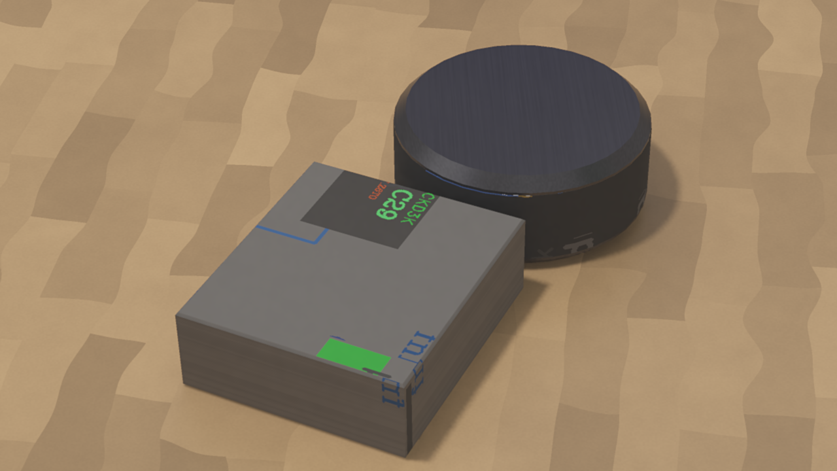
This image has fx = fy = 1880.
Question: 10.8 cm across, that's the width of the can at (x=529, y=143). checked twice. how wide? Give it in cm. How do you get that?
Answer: True span ≈ 10.8 cm (as stated)
So the width is 10.8 cm.
